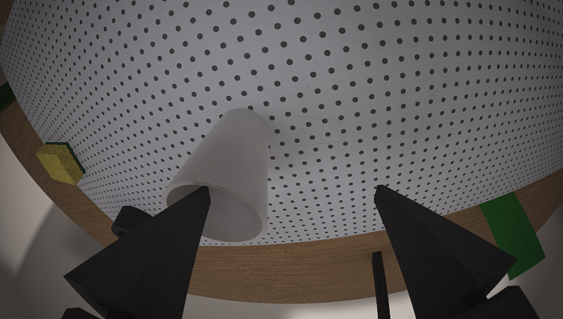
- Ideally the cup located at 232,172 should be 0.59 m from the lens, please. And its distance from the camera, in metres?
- About 0.115 m
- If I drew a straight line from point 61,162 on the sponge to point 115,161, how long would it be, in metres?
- About 0.118 m
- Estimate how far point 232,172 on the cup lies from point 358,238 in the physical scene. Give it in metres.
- About 1.835 m
